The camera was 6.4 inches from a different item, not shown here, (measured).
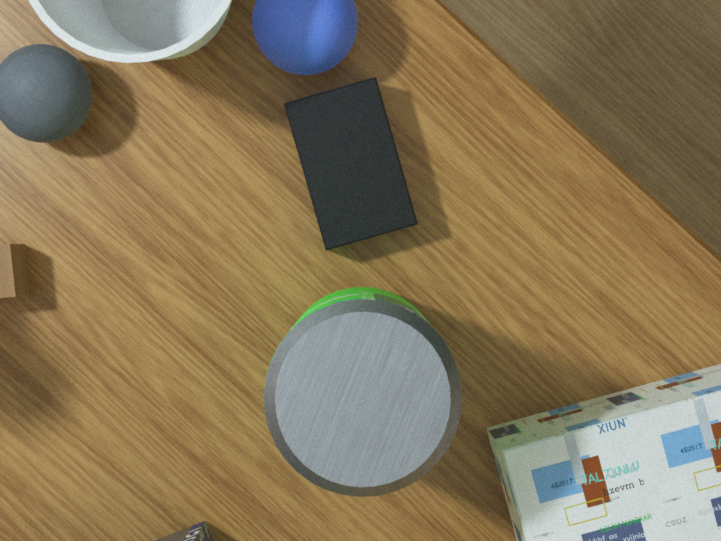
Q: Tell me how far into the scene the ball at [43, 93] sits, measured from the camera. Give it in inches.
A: 19.9
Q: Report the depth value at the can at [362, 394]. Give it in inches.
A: 16.7
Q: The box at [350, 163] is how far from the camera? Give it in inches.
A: 20.6
